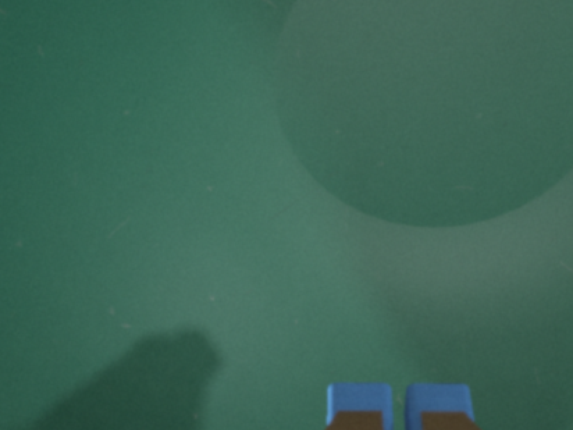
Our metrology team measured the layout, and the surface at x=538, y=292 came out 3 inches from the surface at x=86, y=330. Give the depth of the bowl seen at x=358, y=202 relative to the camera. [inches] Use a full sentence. Relative to the camera, the bowl seen at x=358, y=202 sits at a depth of 5 inches.
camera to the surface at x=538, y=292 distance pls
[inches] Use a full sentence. The range from the camera to the surface at x=538, y=292 is 5 inches.
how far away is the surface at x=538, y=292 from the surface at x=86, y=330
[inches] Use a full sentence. A straight line from the surface at x=86, y=330 to the surface at x=538, y=292 would be 3 inches long.
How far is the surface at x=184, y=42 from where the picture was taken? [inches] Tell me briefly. The surface at x=184, y=42 sits 4 inches from the camera.
